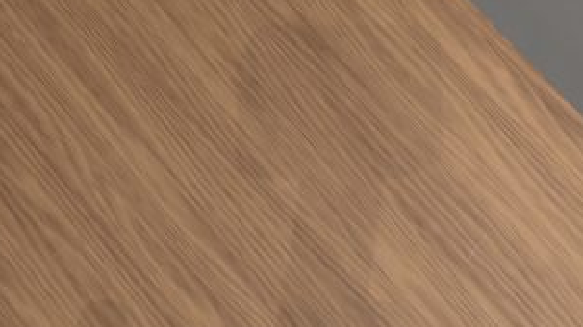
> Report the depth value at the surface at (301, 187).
I'd estimate 16.2 in.
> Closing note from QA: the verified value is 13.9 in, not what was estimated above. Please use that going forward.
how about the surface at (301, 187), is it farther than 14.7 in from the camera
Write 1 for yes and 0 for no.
0
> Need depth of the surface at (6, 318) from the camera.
12.4 in.
